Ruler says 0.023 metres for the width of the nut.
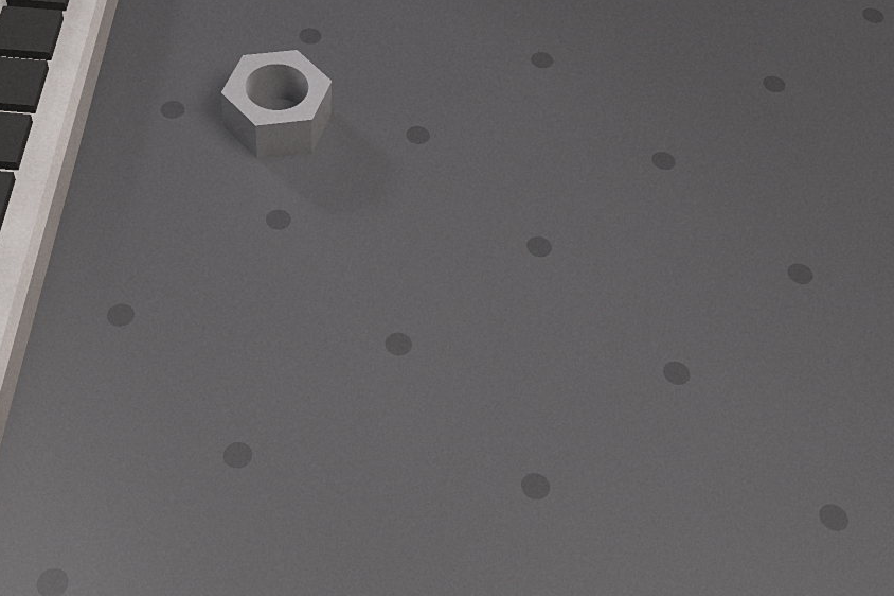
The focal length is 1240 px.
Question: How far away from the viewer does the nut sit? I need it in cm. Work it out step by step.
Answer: True span: about 2.3 cm (as stated)
Edge pixels: (223, 109), (330, 99)
Span in pixels = sqrt((330 - 223)^2 + (109 - 99)^2) = 107 px
Distance = focal length * true span / span in pixels = 1240 * 2.3 / 107 = 26.7 cm
